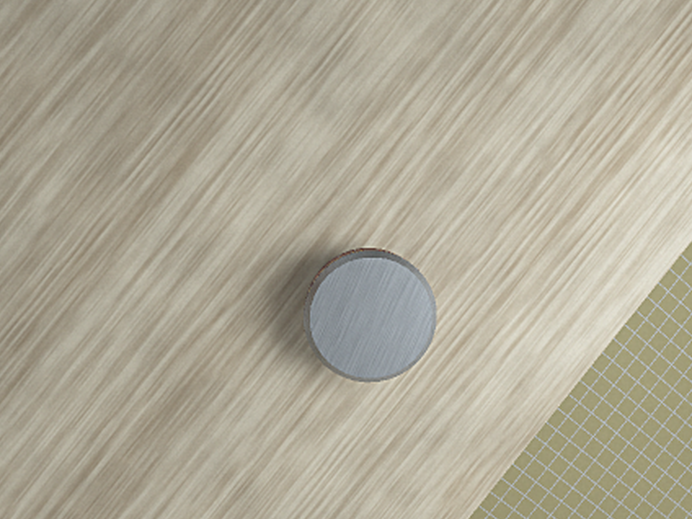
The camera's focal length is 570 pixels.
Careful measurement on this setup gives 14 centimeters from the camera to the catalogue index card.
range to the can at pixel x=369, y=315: 36 centimeters
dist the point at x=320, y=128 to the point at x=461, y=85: 10 centimeters
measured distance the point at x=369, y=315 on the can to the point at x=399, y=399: 8 centimeters
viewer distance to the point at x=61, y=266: 39 centimeters
